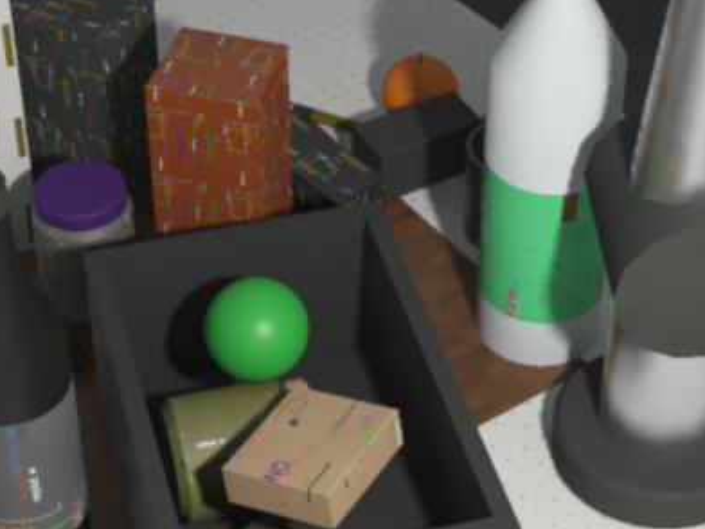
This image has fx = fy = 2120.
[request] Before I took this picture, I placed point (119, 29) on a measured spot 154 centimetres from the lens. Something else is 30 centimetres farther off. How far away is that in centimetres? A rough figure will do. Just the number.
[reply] 184
